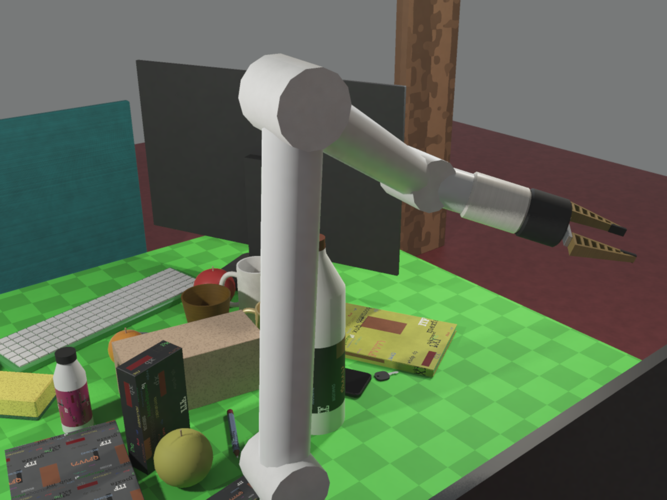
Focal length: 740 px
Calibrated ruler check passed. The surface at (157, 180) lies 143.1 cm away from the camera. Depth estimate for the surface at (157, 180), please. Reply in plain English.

The depth at the surface at (157, 180) is 143.1 cm.

